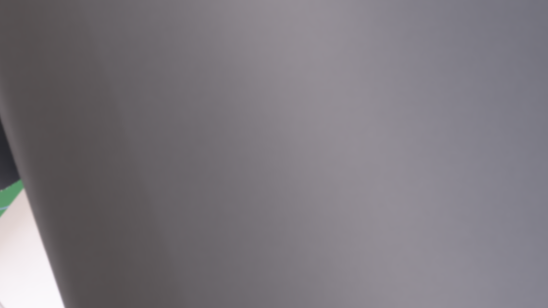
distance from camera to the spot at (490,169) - 23.8 cm
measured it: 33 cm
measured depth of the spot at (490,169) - 33 cm
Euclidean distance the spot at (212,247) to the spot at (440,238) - 4.3 cm
